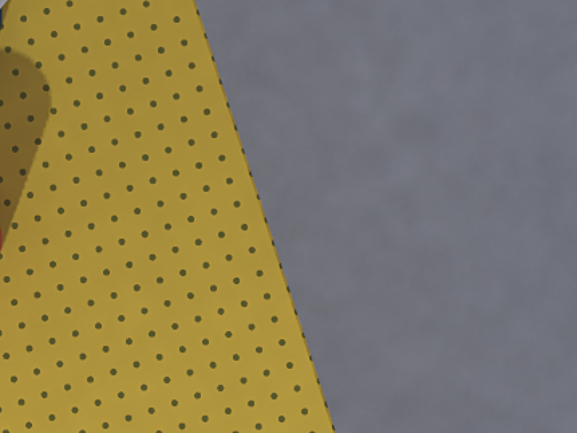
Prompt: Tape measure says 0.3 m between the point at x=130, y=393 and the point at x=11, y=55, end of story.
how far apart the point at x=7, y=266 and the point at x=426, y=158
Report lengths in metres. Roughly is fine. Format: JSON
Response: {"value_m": 1.1}

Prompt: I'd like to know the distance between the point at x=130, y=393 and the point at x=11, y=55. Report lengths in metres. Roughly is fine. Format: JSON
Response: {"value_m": 0.3}

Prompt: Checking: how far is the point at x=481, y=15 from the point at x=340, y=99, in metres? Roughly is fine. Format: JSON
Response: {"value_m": 0.2}

